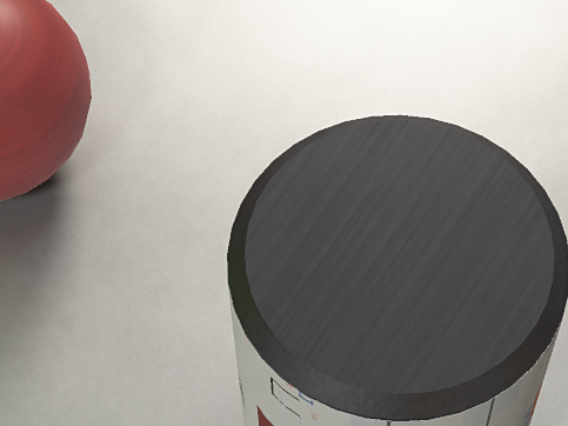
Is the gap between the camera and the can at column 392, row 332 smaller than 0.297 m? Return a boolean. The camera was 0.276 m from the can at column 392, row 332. True
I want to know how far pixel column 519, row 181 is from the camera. 0.291 m
